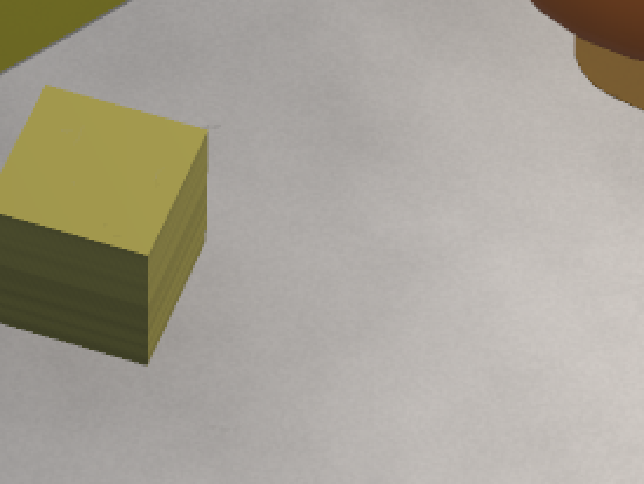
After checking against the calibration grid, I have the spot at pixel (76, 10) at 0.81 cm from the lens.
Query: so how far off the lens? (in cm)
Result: 0.81 cm can't be right. It looks like about 108.4 cm.
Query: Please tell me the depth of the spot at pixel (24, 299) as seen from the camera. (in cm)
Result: Approximately 73.4 cm
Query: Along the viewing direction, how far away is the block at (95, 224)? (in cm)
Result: Approximately 72 cm
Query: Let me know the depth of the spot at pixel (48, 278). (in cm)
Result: Approximately 72.9 cm
